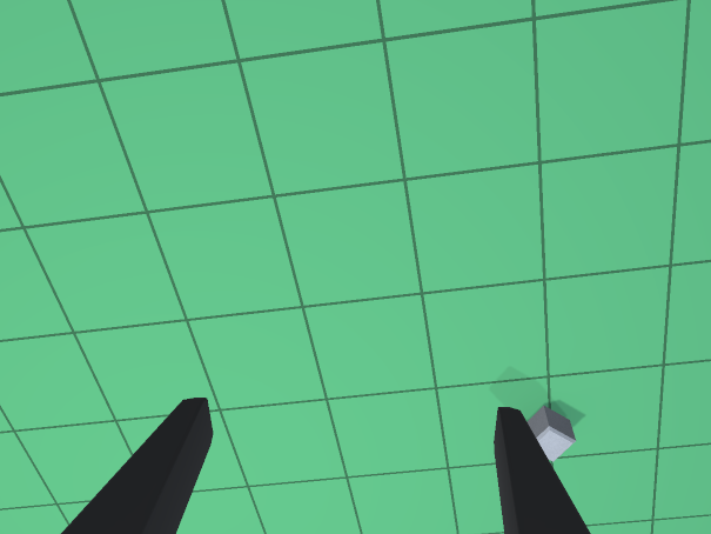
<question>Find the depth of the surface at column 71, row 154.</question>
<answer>270 mm.</answer>
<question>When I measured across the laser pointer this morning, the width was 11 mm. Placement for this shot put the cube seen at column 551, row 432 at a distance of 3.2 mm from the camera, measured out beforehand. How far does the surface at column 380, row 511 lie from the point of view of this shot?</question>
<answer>359 mm.</answer>
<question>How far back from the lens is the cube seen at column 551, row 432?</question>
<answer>I think there's been a mix-up: it looks like 299 mm, not 3.2 mm.</answer>
